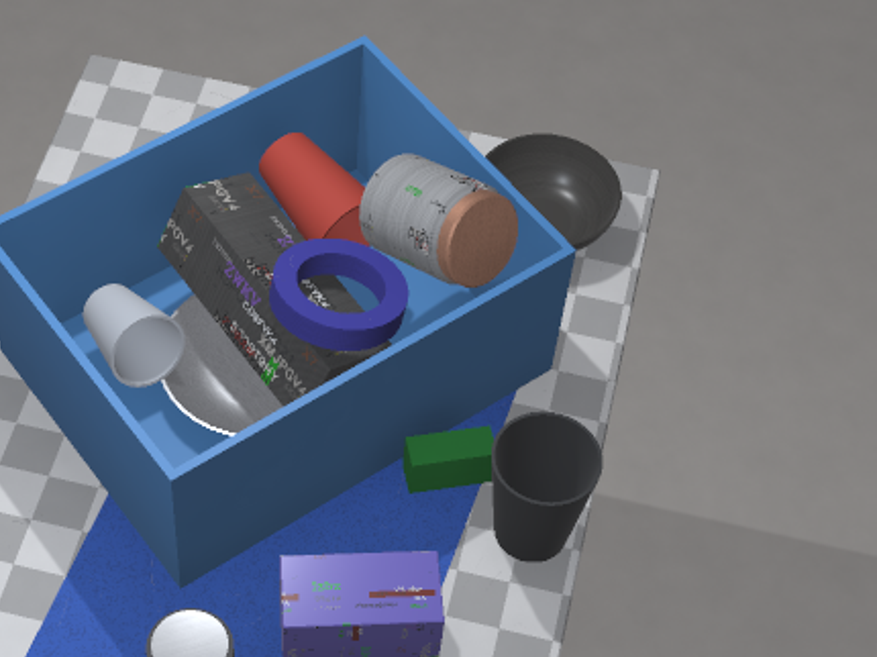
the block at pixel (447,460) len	0.07 meters
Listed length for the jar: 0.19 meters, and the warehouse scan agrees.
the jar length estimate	0.19 meters
